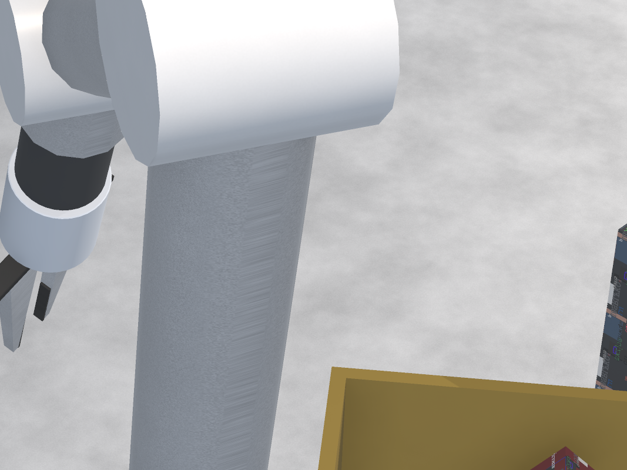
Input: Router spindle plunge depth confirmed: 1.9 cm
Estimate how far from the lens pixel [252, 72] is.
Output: 69.3 cm
